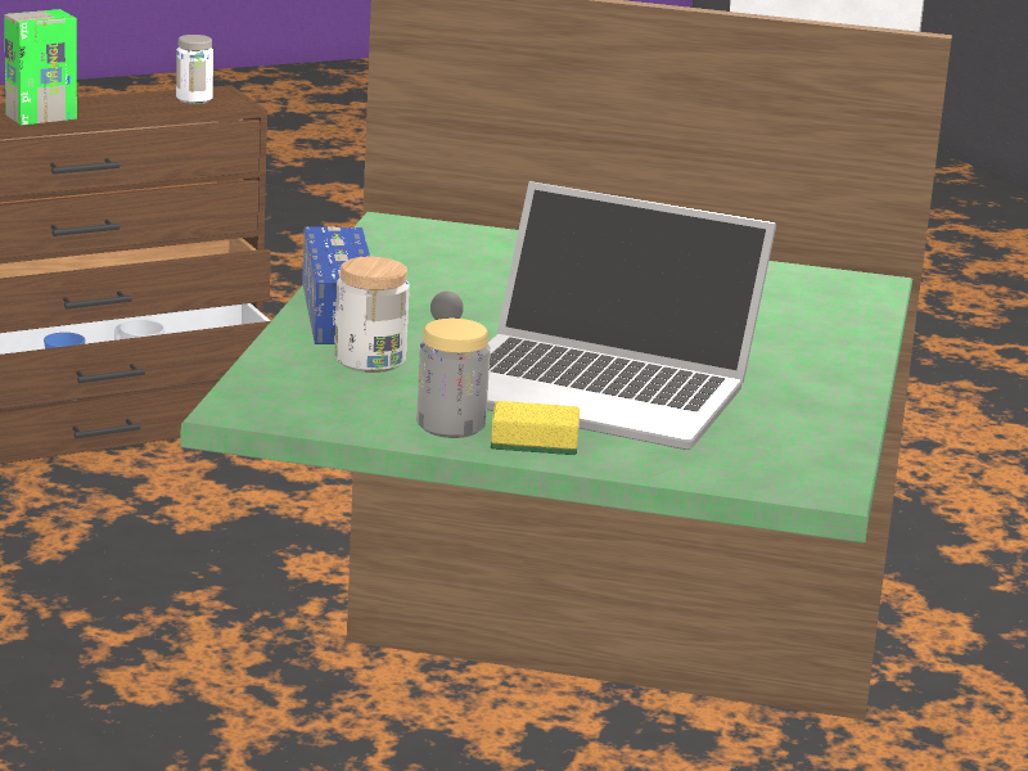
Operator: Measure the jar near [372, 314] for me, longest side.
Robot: 0.4 ft
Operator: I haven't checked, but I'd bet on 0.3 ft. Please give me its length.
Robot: 0.4 ft
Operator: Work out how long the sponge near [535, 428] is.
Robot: 0.3 ft
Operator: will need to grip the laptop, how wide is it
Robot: 1 ft
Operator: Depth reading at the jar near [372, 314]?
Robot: 9.3 ft
